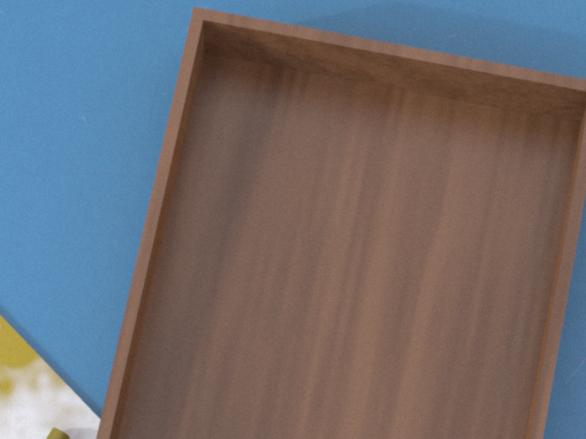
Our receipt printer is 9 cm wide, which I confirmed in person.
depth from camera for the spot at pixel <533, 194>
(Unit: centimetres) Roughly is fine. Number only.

91

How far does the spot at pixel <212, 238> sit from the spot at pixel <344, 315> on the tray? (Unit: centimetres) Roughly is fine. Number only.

5

